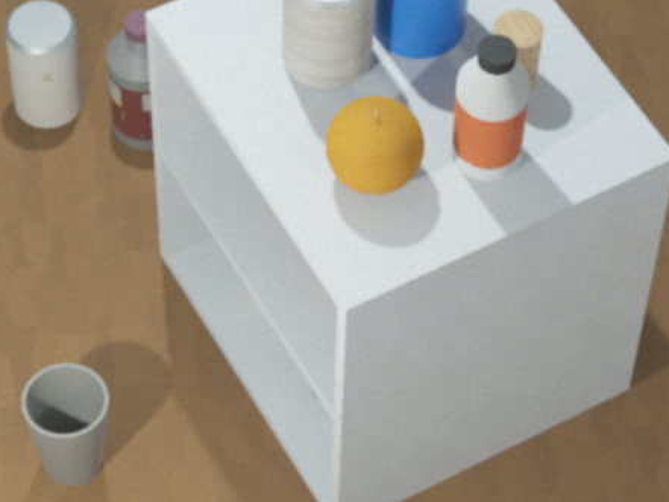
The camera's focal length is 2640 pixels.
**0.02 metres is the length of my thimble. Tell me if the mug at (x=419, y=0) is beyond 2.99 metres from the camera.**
no

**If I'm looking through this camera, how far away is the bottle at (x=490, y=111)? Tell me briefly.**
About 2.02 metres.

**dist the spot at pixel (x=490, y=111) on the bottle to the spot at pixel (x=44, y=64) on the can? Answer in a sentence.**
My estimate is 0.6 metres.

